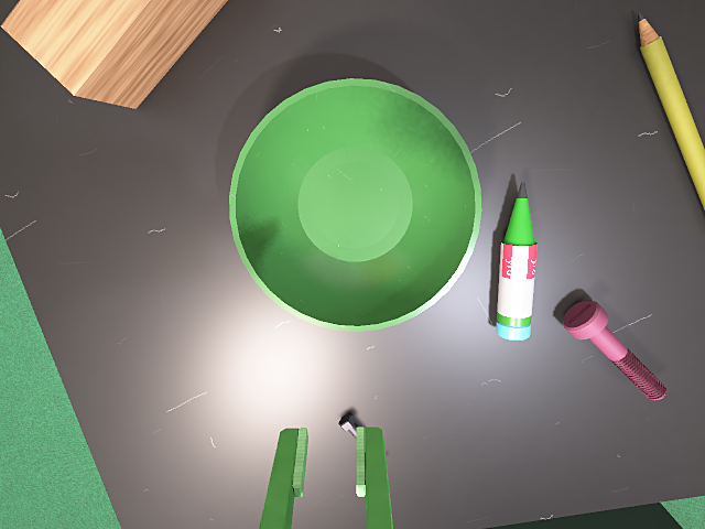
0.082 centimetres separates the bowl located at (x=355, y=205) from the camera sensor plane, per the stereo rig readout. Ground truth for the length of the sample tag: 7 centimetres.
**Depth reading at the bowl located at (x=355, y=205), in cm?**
I think there's been a mix-up: it looks like 23.8 centimetres, not 0.082 centimetres.

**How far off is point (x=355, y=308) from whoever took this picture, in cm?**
22.9 centimetres

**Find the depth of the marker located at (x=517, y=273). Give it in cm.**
23.2 centimetres

